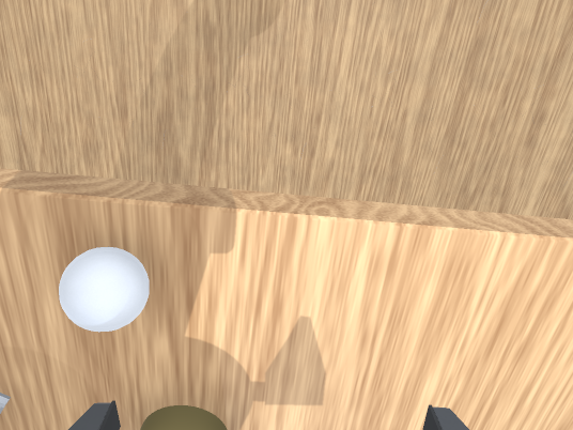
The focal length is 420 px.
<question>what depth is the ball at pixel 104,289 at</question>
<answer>7.5 in</answer>
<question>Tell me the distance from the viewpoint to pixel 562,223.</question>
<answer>9.7 in</answer>
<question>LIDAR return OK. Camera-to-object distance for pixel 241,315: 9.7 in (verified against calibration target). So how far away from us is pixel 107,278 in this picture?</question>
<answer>7.6 in</answer>
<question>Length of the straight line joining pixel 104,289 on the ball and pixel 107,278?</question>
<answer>0.2 in</answer>
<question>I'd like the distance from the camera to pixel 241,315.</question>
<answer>9.7 in</answer>
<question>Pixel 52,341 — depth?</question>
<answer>9.9 in</answer>
